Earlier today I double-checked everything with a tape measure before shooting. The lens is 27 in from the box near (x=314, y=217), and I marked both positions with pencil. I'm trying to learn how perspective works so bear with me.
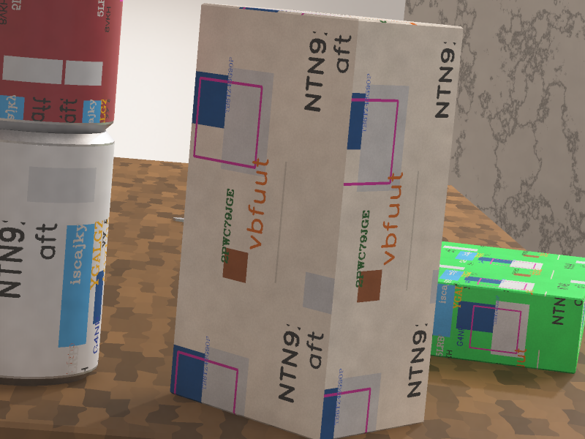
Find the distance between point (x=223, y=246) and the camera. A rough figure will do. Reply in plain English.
The camera is 28 in from point (x=223, y=246).
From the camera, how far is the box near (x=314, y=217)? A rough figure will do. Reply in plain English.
Using the given value, 27 in.
